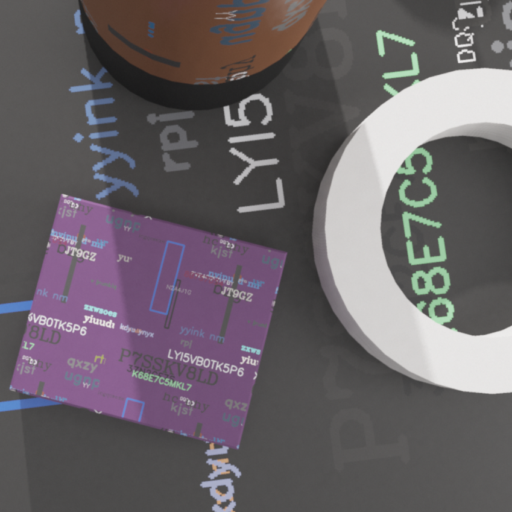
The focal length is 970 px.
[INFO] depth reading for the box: 0.334 m
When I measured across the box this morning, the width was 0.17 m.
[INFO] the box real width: 0.17 m
